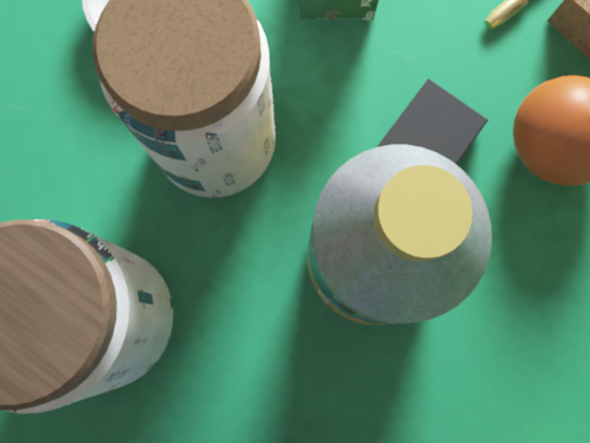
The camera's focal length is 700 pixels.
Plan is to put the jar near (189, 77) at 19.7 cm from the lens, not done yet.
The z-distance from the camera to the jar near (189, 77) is 24.8 cm.
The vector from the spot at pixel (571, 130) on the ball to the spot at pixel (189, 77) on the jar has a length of 19.2 cm.
